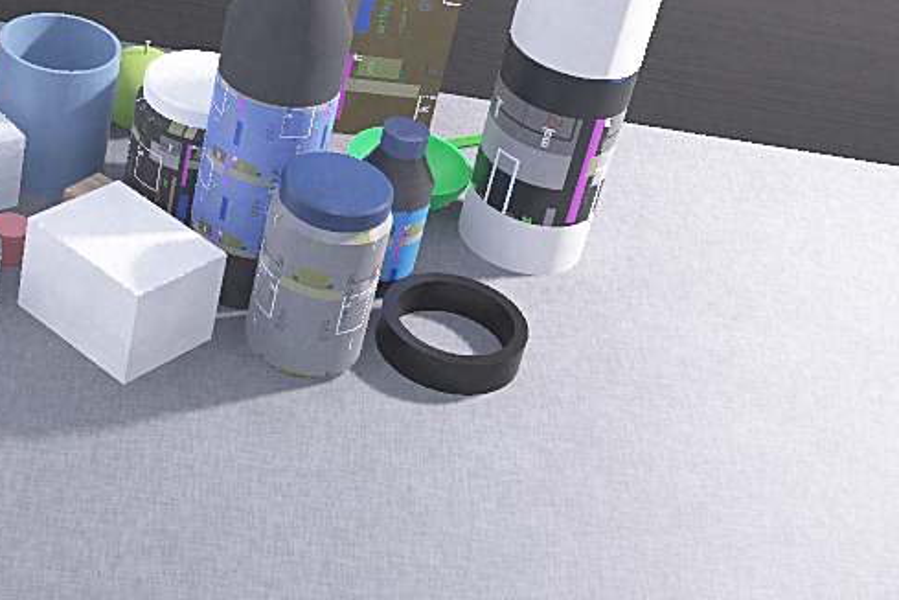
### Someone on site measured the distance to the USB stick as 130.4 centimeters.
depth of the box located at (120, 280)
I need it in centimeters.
around 105.5 centimetres

